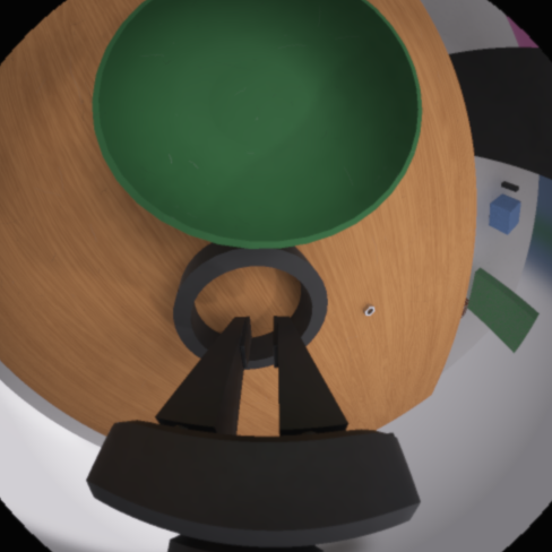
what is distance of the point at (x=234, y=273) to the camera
About 139 millimeters.
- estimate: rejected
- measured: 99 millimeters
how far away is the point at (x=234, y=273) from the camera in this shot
99 millimeters.
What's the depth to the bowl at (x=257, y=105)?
About 63 millimeters.
